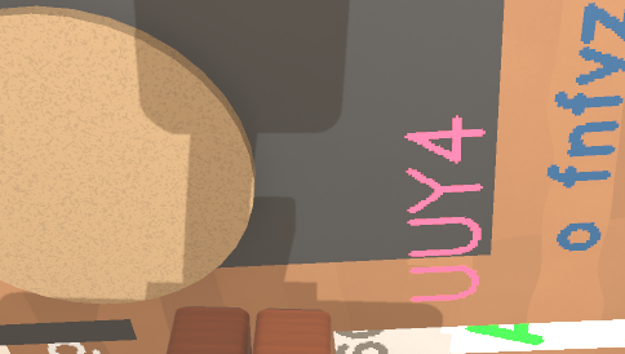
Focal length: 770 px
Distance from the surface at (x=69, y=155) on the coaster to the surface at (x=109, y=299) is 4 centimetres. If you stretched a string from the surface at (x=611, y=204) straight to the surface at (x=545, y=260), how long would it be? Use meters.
It comes to 0.019 m.
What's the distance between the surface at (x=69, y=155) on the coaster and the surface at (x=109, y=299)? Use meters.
That's given as 0.04 m.
